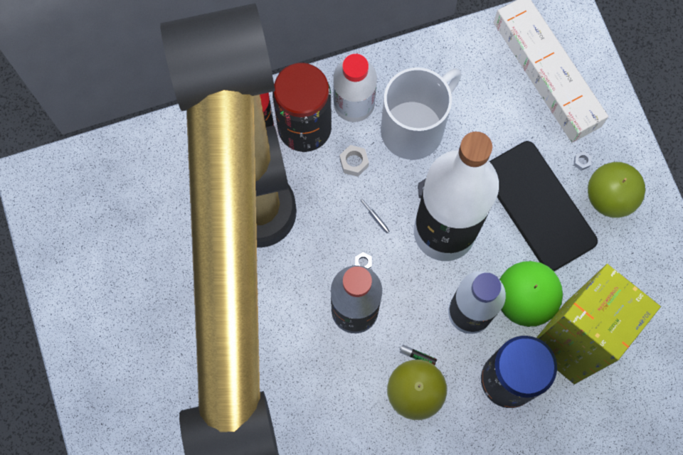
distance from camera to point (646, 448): 119.2 centimetres
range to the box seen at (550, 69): 127.7 centimetres
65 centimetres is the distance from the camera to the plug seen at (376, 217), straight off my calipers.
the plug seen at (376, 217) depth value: 65 centimetres
